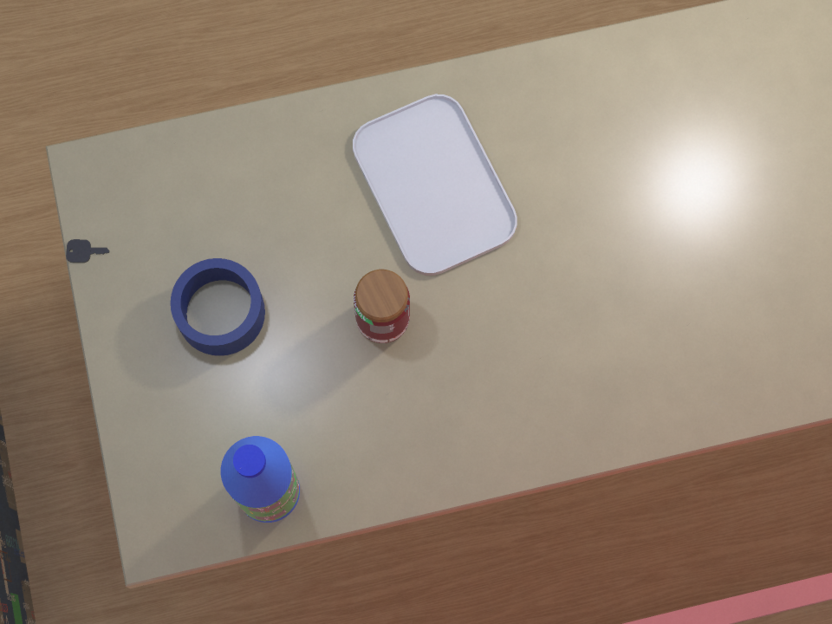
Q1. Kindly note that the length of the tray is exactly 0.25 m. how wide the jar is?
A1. 0.07 m.

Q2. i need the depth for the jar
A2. 1.91 m.

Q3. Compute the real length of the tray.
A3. 0.25 m.

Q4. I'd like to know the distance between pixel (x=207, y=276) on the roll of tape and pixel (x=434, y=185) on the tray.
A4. 0.35 m.

